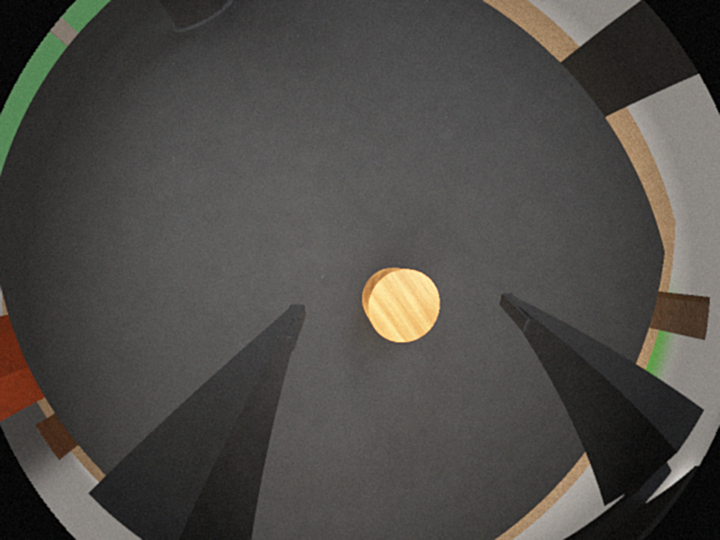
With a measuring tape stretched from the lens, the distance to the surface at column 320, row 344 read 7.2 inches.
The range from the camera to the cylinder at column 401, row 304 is 5.9 inches.
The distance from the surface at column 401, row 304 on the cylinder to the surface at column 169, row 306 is 7.7 inches.
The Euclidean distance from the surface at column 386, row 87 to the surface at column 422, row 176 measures 3.8 inches.
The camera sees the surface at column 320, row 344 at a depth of 7.2 inches.
